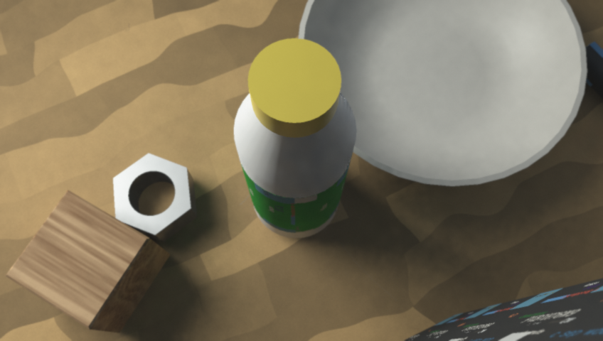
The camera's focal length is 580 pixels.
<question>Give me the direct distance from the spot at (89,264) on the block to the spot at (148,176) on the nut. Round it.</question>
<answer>I get 6 cm.</answer>
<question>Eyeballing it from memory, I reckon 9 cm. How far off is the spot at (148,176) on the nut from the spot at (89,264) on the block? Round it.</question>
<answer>The distance is about 6 cm.</answer>
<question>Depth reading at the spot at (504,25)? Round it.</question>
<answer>Depth: 34 cm.</answer>
